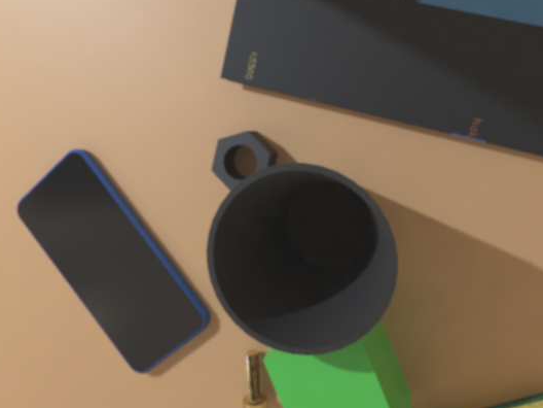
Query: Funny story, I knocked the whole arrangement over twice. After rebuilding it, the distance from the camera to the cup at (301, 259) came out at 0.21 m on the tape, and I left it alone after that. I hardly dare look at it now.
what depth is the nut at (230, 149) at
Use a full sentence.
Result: The distance from the camera to the nut at (230, 149) is 0.207 m.
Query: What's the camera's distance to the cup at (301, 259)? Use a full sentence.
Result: The camera is separated from the cup at (301, 259) by 0.21 m.
